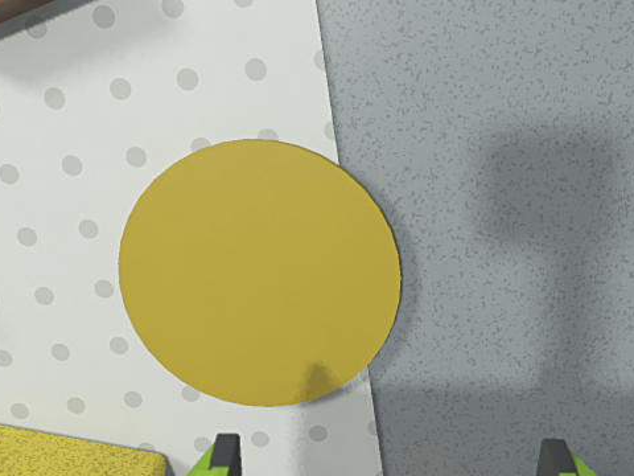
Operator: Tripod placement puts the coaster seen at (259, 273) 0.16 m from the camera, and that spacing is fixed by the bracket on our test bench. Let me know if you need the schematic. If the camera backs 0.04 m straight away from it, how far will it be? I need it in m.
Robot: 0.2 m
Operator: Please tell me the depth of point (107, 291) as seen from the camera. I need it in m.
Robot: Approximately 0.168 m
